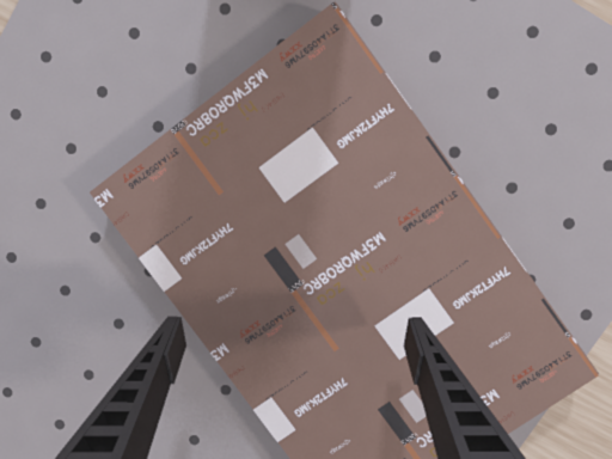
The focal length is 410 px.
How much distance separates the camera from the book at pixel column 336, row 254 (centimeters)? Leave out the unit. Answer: 18.9
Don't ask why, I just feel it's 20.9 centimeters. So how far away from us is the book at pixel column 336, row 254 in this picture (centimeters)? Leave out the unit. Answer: 18.9
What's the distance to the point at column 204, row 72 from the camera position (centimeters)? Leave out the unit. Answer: 20
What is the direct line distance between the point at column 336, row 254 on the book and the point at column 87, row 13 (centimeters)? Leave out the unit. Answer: 16.7
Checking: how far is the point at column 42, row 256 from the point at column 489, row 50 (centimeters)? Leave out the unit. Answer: 24.3
